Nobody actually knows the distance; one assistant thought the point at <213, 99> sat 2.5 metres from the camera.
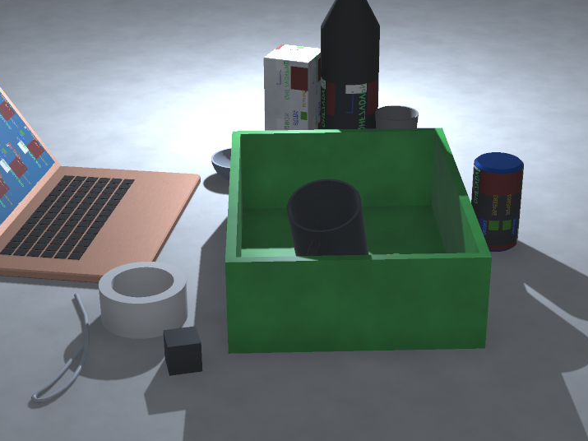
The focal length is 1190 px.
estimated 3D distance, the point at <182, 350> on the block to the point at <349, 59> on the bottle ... 0.6 metres
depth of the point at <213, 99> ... 2.16 metres
